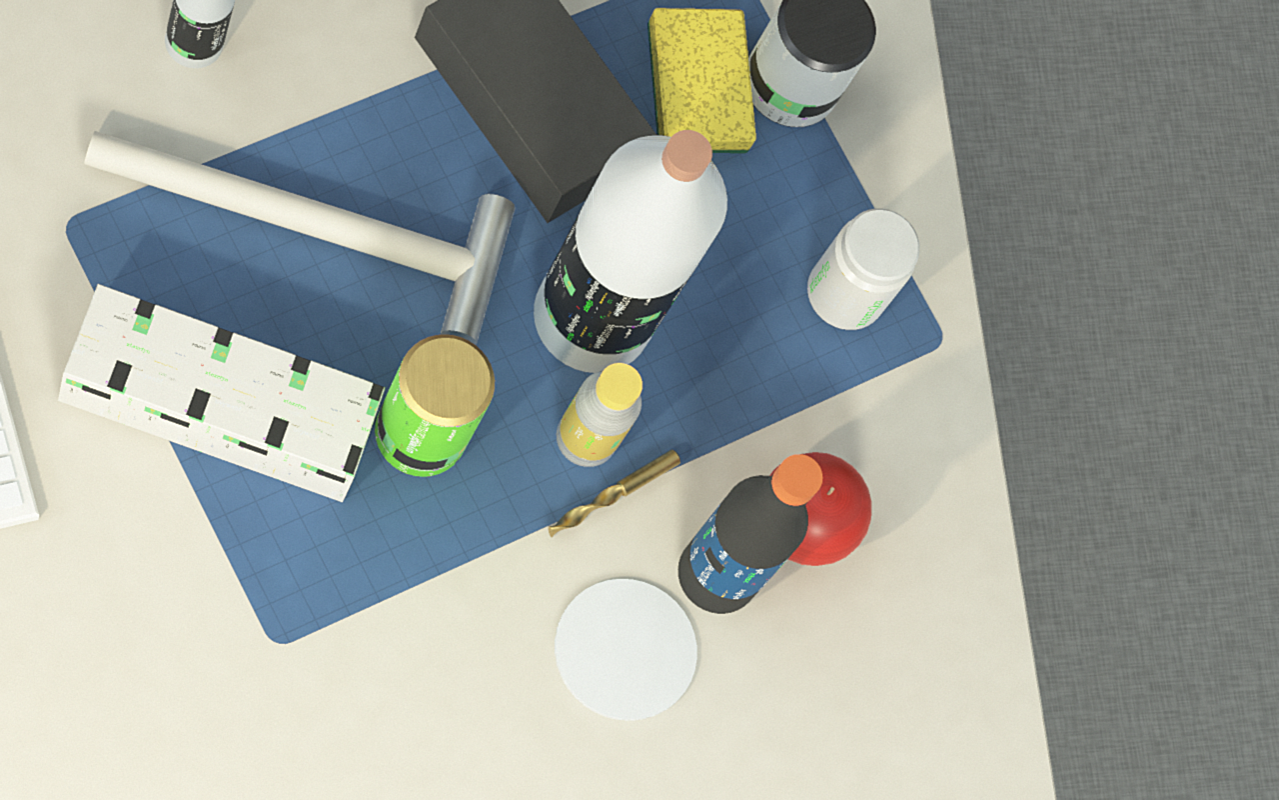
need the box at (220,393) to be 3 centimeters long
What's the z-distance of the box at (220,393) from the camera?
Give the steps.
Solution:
Actual size: about 20.9 cm
Endpoints: (76, 341), (364, 444)
Apparent size = sqrt((364 - 76)^2 + (444 - 341)^2) = 306 px
Focal length: about 3620 px
Depth = focal length * actual size / apparent size = 3620 * 20.9 / 306 = 247.2 cm
